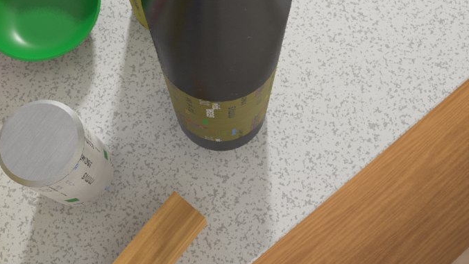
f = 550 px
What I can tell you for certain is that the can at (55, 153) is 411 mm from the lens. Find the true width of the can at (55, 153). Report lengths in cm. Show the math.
Distance = 41.1 cm (as stated)
Opposite edges: (37, 192), (76, 114)
Span in the image = √((76 − 37)² + (192 − 114)²) = 87 px
Actual span = distance × span in the image ÷ focal length = 41.1 × 87 ÷ 550 = 6.5 cm
